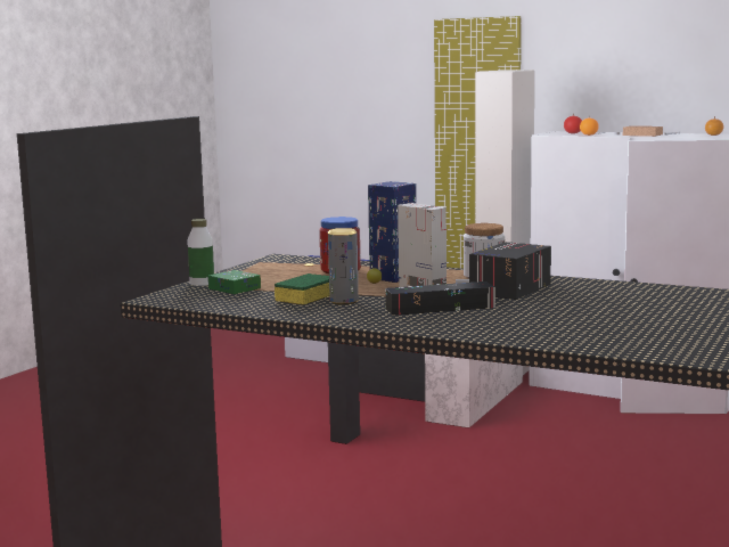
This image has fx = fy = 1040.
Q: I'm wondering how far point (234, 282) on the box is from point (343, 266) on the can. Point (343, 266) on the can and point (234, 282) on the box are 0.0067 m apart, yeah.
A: That 0.0067 m doesn't fit this picture. I'd estimate 0.24 m.
